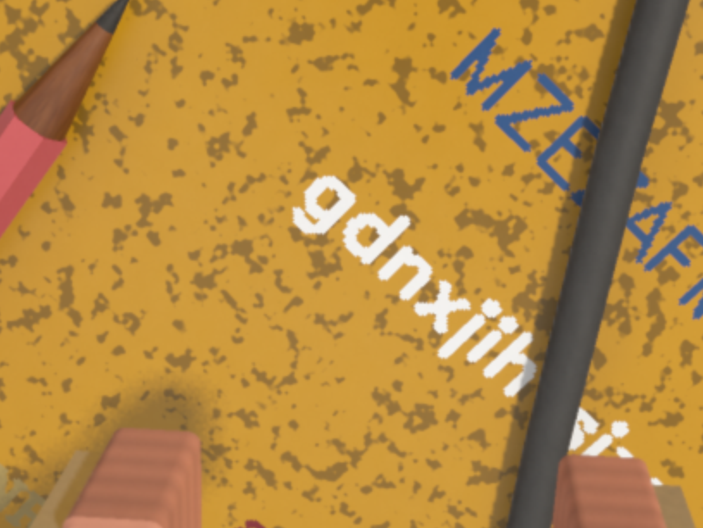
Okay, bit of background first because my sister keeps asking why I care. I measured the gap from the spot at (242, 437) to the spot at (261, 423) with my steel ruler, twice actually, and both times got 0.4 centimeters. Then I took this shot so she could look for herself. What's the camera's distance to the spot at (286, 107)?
17.6 centimeters
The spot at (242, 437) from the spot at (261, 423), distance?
0.4 centimeters
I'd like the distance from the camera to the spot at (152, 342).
18.9 centimeters
